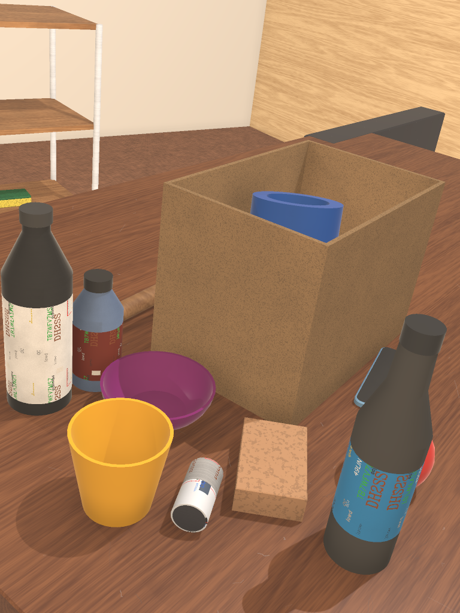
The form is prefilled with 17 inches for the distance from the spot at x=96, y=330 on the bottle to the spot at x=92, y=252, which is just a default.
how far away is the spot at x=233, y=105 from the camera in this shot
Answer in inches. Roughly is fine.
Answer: 196
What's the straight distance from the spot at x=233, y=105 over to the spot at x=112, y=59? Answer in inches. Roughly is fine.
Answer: 42
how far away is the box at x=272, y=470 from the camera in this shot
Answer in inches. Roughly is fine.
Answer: 25
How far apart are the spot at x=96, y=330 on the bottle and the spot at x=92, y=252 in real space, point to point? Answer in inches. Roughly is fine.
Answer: 14
